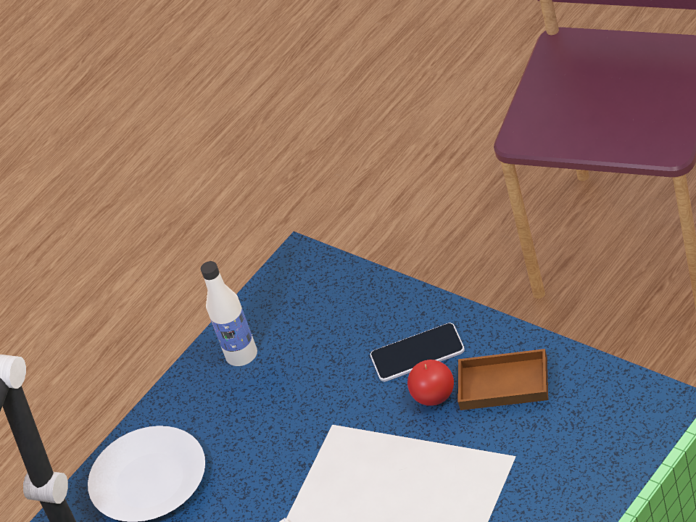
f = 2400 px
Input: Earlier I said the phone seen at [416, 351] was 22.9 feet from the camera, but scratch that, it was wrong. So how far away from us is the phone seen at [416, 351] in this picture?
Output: 14.1 feet.
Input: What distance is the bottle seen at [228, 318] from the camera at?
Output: 14 feet.
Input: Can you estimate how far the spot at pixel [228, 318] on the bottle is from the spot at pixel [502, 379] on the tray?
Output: 1.6 feet.
